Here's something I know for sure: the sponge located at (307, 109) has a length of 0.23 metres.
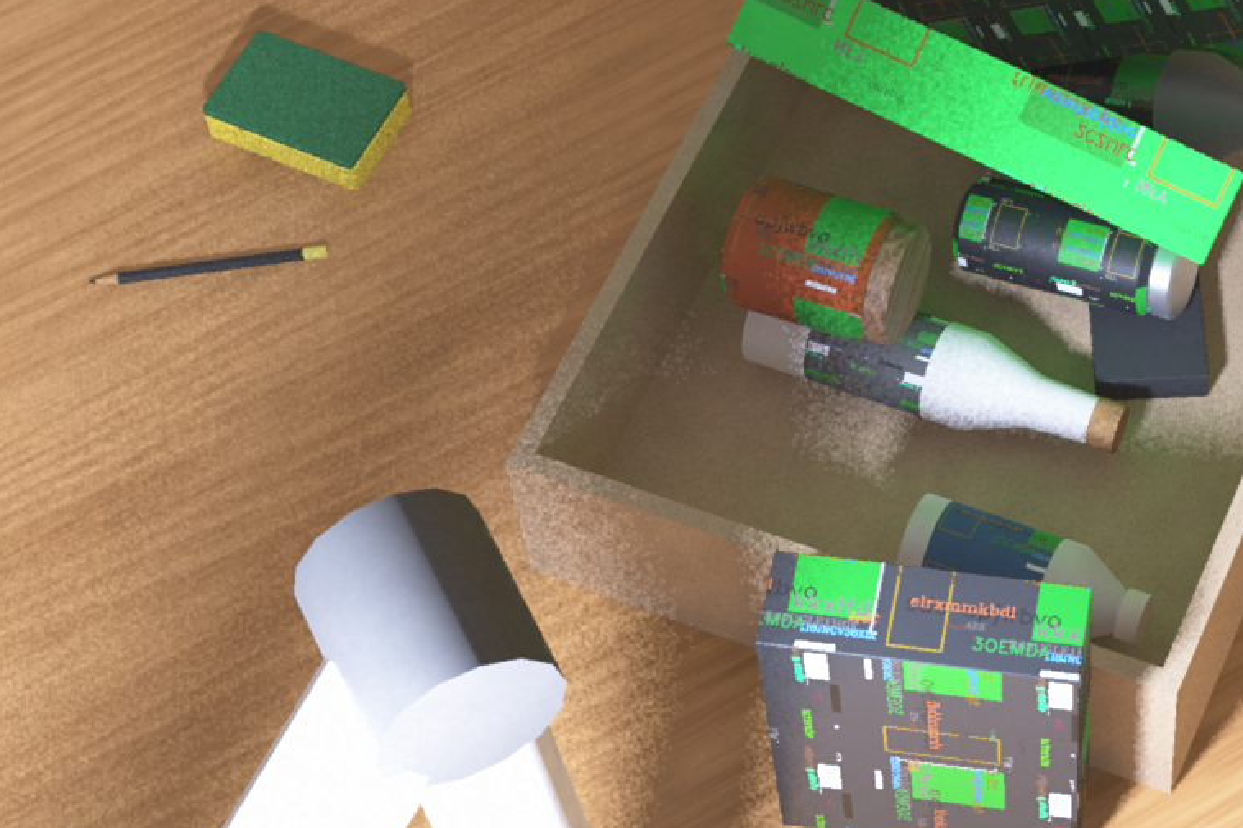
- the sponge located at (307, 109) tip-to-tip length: 0.23 metres.
